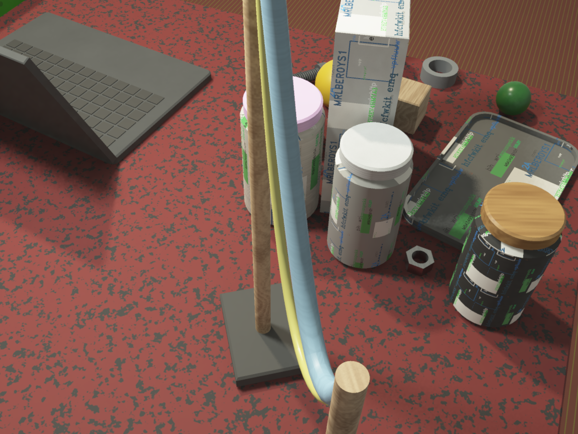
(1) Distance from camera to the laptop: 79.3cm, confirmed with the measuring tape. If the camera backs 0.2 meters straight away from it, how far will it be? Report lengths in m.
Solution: Going by the figure you gave, it's 0.993 meters.
